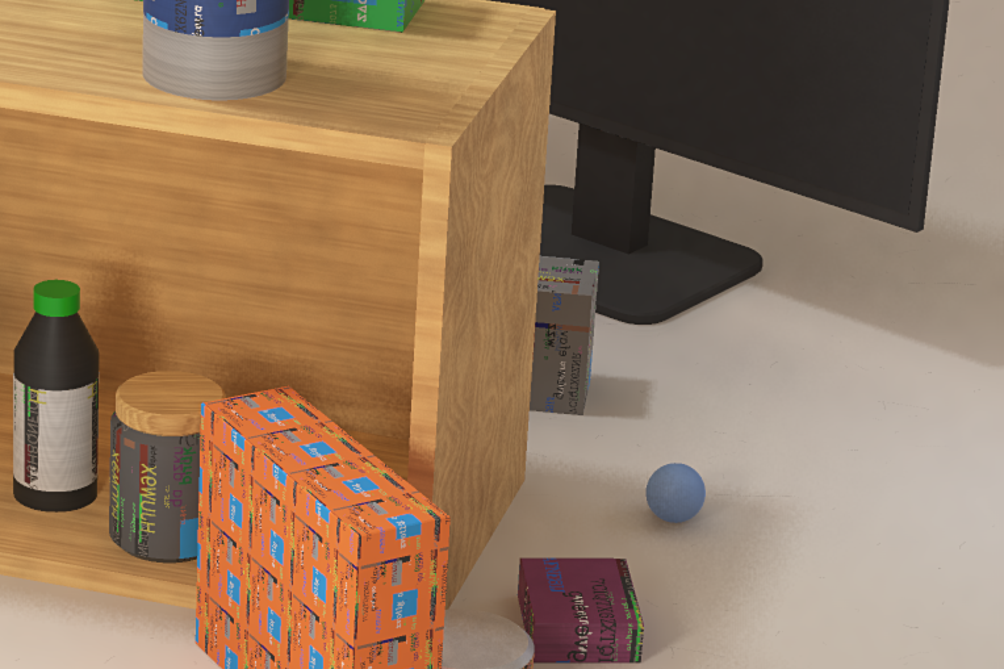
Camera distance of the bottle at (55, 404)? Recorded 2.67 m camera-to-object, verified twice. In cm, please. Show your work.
Distance from the camera ~ 267.0 cm, as given
So the depth is 267.0 cm.
